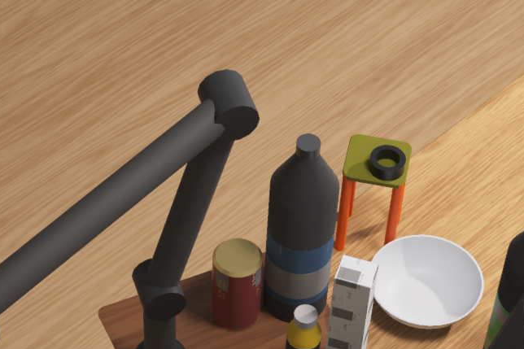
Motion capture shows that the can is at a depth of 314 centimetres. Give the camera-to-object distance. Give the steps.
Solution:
Depth = 314.0 cm, as given
No estimate is needed, so the answer is 314.0 cm.
